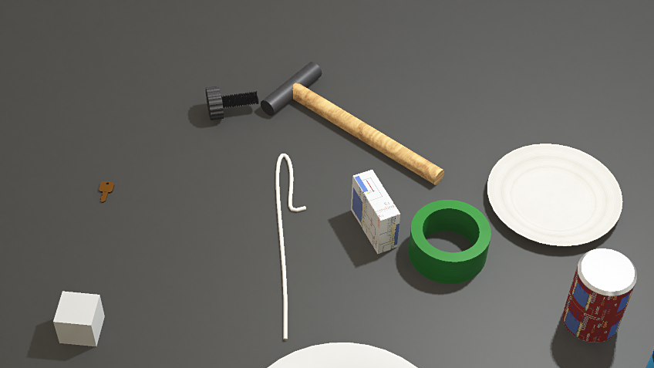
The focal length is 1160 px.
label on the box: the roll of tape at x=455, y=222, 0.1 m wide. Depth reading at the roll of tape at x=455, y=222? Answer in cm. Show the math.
Real size ≈ 10.0 cm (your figure)
Edges: (410, 235), (488, 248)
Size in pixels = √((488 - 410)² + (248 - 235)²) = 79 px
Depth = focal length · real size / size in pixels = 1160 · 10.0 / 79 = 146.8 cm
